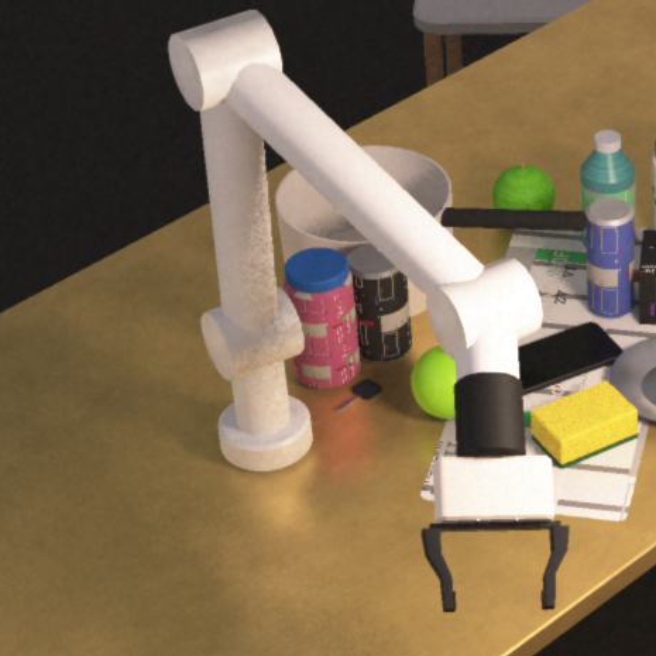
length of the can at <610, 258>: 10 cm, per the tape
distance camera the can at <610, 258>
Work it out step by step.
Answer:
Real size: about 10.0 cm (given)
Opposite edges: (610, 198), (610, 318)
Size in the image = 318 - 198 = 120 px
Focal length: about 2240 px
Distance = focal length * real size / size in the image = 2240 * 10.0 / 120 = 186.7 cm
